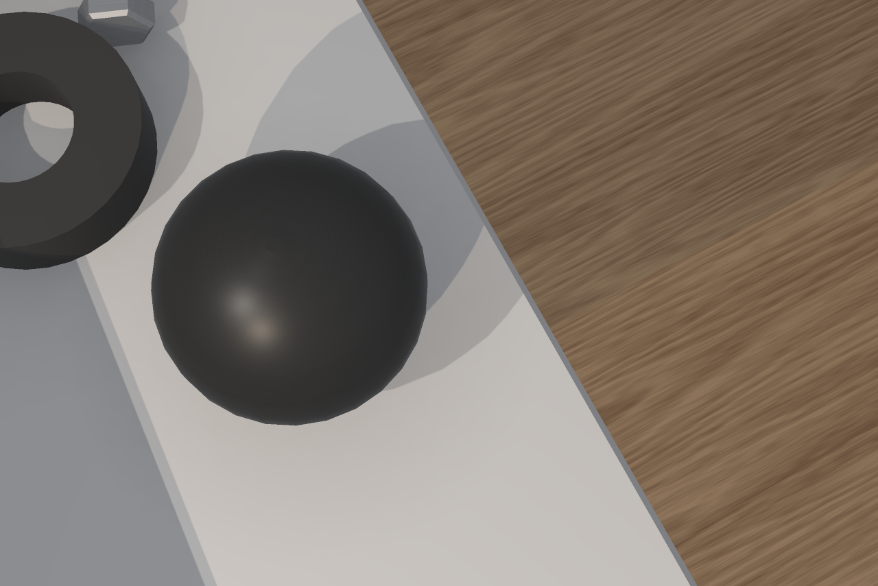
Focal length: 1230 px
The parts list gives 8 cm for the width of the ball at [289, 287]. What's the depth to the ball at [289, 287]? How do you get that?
Real size = 8.0 cm (as stated)
Edge pixels: (192, 190), (386, 384)
Size in pixels = √((386 - 192)² + (384 - 190)²) = 274 px
Distance from the camera = focal length · real size / size in pixels = 1230 · 8.0 / 274 = 35.9 cm
